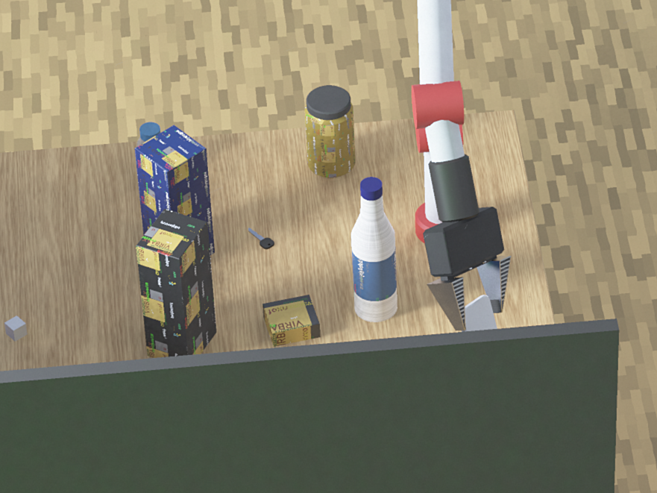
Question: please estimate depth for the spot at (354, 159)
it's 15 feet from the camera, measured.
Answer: 15 feet

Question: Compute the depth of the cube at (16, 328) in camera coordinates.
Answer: 14.3 feet

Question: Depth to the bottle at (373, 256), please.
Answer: 14.1 feet

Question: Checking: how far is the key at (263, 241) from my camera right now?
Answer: 14.7 feet

